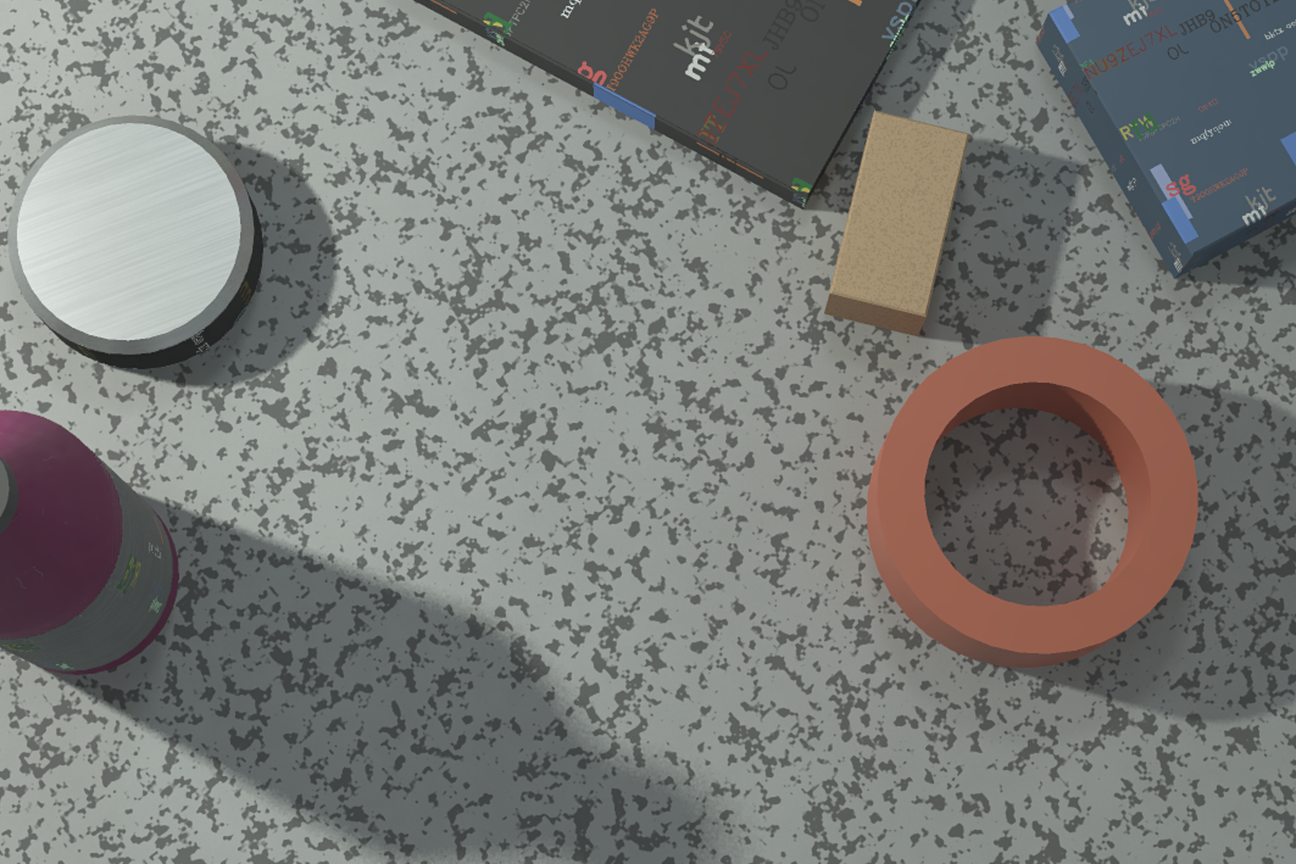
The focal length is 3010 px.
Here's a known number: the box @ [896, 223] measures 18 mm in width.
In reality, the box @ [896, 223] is 18 mm wide.
